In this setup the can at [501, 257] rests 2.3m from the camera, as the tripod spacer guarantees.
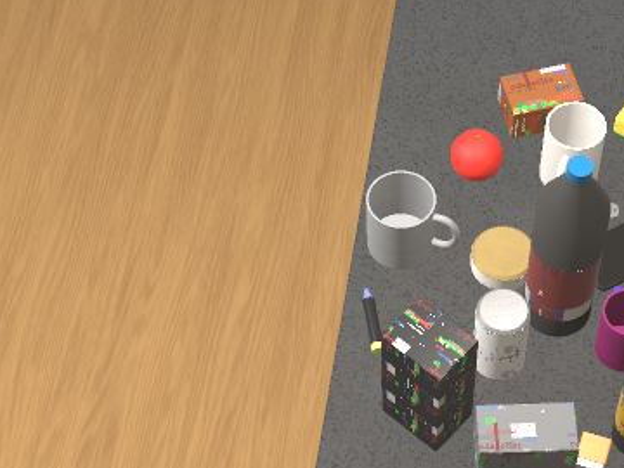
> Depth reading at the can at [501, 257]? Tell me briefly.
That's given as 2.3m.
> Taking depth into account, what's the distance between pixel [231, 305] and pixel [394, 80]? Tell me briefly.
1m
